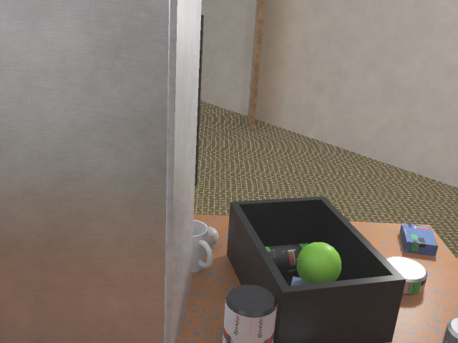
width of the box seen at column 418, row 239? 2.8 inches
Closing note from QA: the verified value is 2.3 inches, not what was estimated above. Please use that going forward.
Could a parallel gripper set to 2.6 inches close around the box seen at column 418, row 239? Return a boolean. True
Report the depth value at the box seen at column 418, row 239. 35.6 inches
